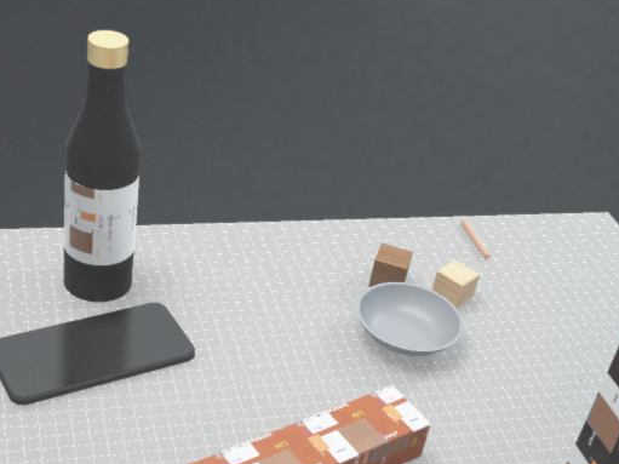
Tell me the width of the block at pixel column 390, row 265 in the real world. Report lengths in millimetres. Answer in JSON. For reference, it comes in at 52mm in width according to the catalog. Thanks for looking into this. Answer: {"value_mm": 52}
